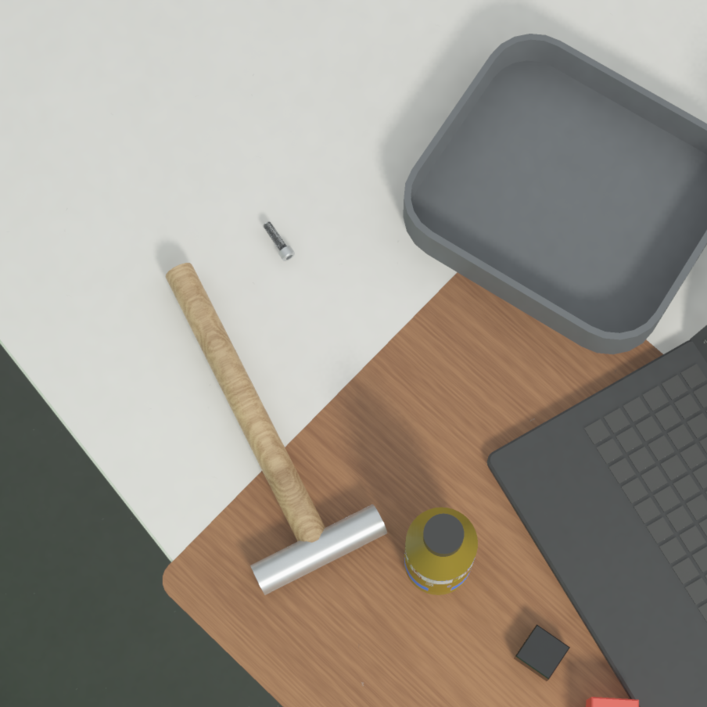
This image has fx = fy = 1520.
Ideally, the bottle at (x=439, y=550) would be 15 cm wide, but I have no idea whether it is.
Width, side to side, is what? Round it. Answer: 5 cm or so.
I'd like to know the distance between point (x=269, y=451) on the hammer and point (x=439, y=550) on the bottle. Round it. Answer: Around 19 cm, point to point.
